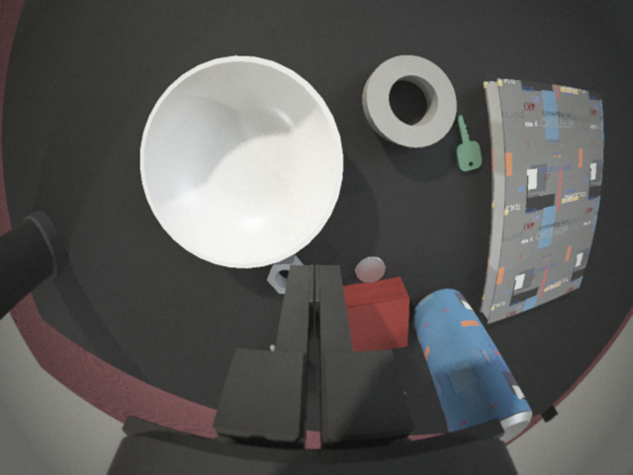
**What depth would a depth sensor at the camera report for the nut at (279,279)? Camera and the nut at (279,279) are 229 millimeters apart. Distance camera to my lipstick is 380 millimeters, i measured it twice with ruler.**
229 millimeters.

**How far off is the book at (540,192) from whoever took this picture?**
170 millimeters.

